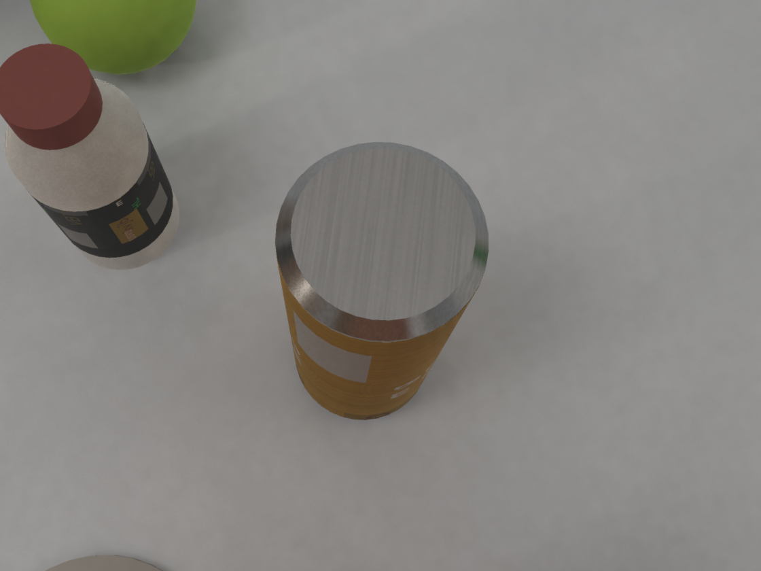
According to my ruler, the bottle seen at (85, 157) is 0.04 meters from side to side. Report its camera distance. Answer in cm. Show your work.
Physical size: about 4.0 cm (given)
Endpoints: (34, 199), (137, 111)
Apparent size = sqrt((137 - 34)^2 + (199 - 111)^2) = 135 px
Focal length: about 790 px
Distance from the camera = focal length * physical size / apparent size = 790 * 4.0 / 135 = 23.4 cm
